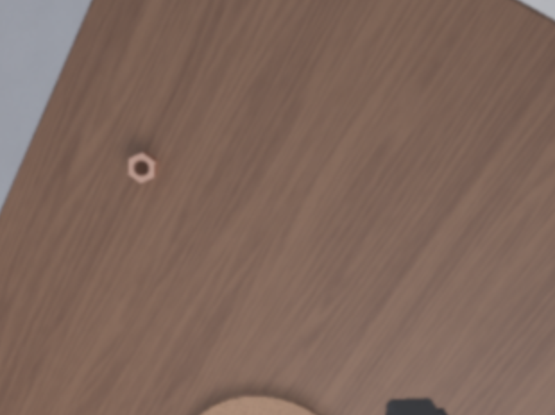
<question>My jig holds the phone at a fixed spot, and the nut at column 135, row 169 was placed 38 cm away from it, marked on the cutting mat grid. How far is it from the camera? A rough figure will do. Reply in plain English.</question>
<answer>The camera sees the nut at column 135, row 169 at a depth of 38 cm.</answer>
